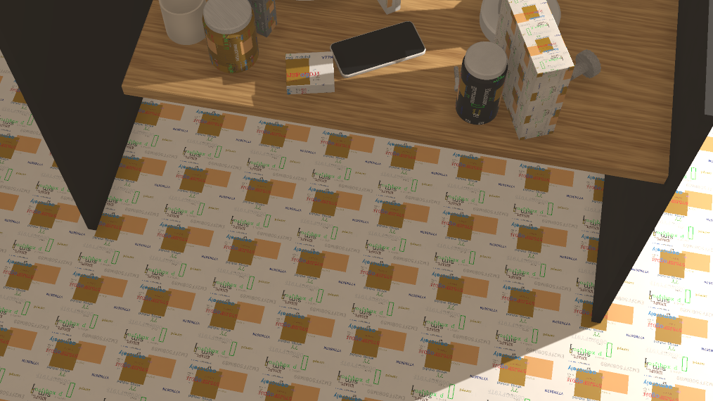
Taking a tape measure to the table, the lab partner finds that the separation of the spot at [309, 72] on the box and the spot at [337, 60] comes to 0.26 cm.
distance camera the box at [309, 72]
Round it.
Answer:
179 cm
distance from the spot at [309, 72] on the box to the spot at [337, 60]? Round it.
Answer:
0.26 cm can't be right. It looks like about 6 cm.
